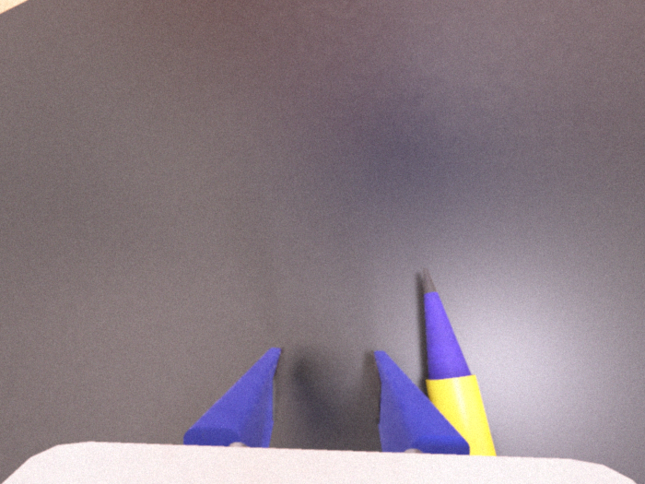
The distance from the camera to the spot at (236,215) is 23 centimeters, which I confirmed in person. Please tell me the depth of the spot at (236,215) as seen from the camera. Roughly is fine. No need to estimate: it's 23 centimeters.
